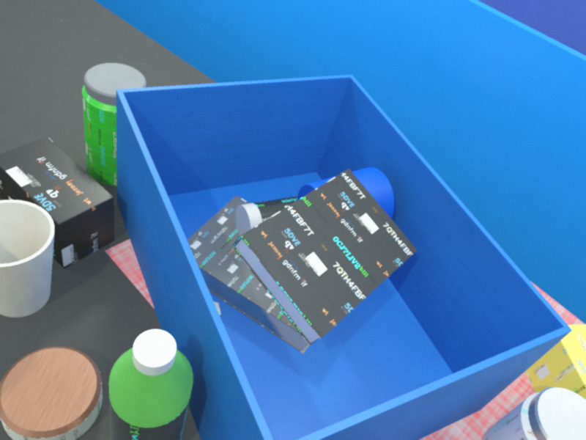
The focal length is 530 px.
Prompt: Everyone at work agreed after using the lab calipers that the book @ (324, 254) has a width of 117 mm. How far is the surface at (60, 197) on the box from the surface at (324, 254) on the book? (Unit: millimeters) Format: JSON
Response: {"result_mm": 287}

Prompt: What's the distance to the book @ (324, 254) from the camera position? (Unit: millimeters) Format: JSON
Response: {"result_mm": 515}

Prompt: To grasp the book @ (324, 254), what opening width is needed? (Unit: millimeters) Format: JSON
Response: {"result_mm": 117}

